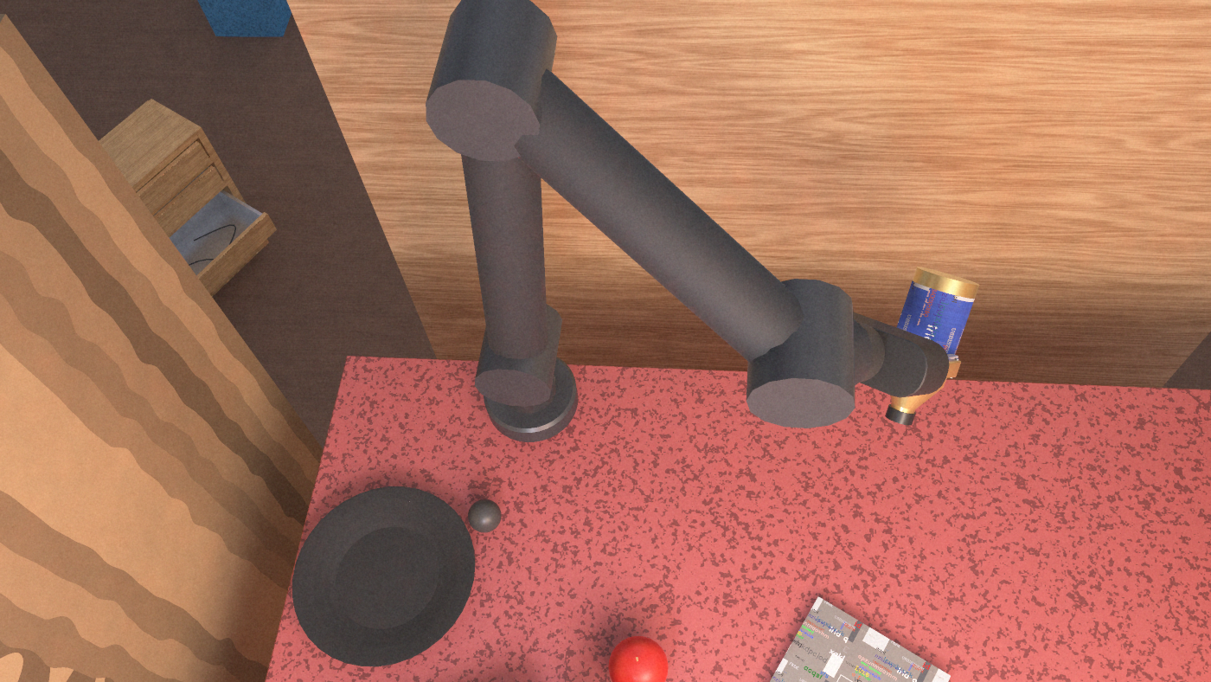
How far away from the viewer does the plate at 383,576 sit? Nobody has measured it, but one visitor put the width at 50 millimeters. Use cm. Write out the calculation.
Actual size: about 21.3 cm
Endpoints: (312, 642), (454, 511)
Size in pixels = sqrt((454 - 312)^2 + (642 - 511)^2) = 193 px
Focal length: about 980 px
Distance = focal length * actual size / size in pixels = 980 * 21.3 / 193 = 108.2 cm
